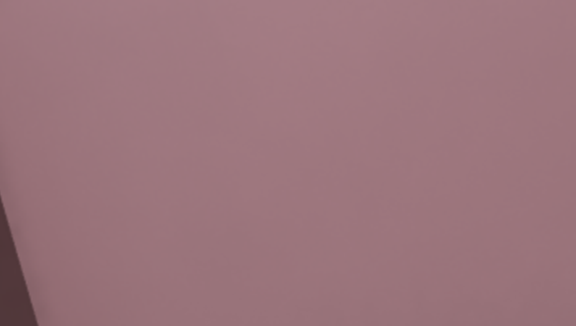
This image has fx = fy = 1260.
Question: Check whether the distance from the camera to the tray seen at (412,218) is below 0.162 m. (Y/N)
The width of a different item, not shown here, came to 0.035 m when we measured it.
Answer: N.

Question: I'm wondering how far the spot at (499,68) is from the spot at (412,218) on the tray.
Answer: 0.032 m.

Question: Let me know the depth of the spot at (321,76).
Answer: 0.223 m.

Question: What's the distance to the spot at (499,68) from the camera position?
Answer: 0.222 m.

